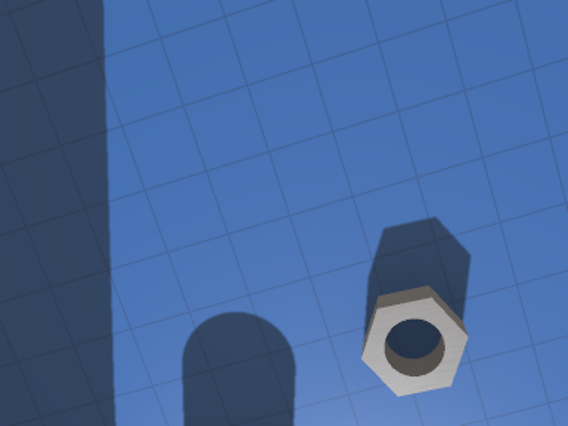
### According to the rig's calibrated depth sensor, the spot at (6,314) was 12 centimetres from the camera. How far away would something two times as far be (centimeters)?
24 cm

